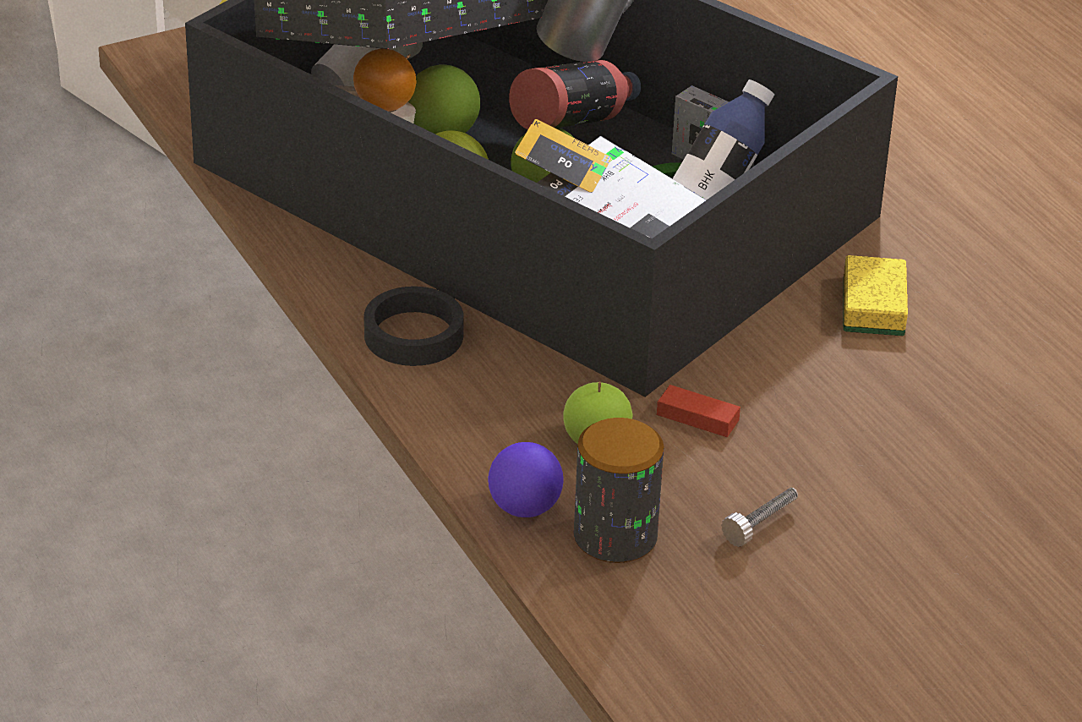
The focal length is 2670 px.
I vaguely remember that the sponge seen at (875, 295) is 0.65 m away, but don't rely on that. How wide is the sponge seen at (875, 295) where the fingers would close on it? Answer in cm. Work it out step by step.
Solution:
Distance ~ 260.7 cm
Edge pixels: (843, 295), (906, 295)
Size in the image = 906 - 843 = 63 px
True size = distance * size in the image / focal length = 260.7 * 63 / 2670 = 6.2 cm
